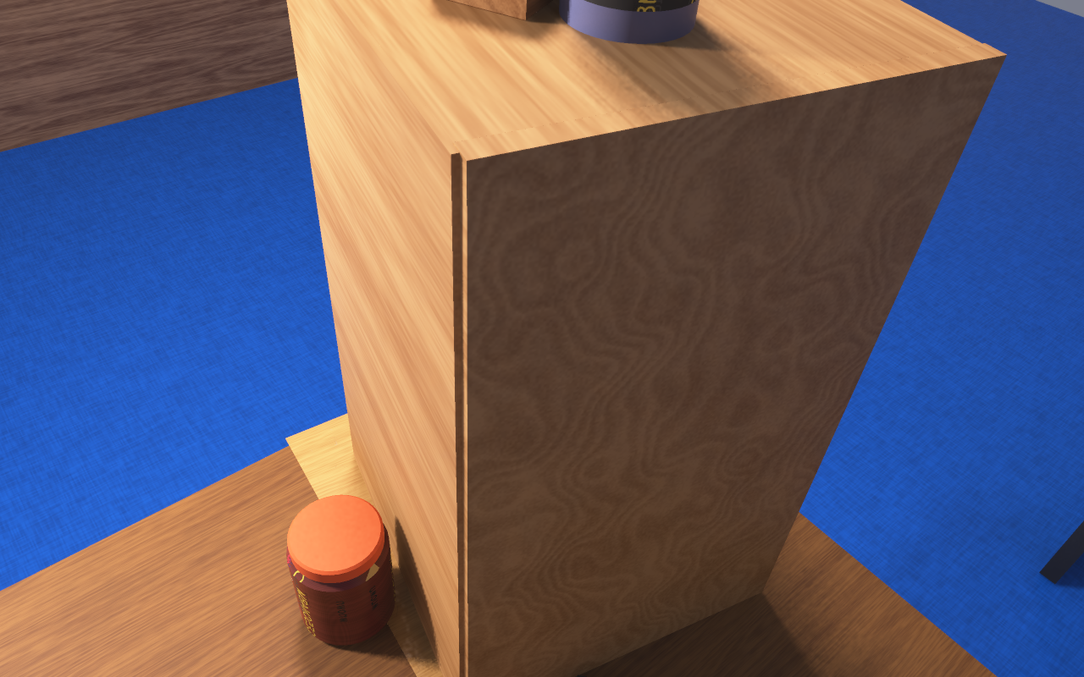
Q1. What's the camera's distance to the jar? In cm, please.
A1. 61.2 cm

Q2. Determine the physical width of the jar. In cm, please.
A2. 7.3 cm

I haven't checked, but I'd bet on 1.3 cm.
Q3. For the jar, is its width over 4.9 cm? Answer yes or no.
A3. yes

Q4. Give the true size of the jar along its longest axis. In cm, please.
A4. 12.3 cm

